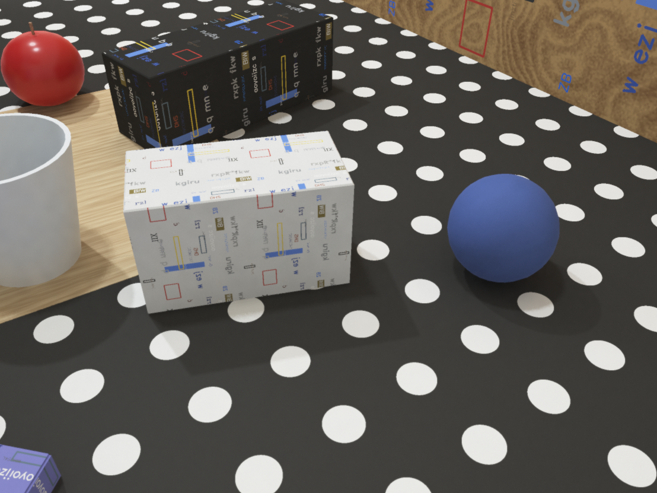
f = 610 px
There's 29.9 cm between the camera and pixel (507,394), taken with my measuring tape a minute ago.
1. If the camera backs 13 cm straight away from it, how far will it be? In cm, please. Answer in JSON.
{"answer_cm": 42.9}
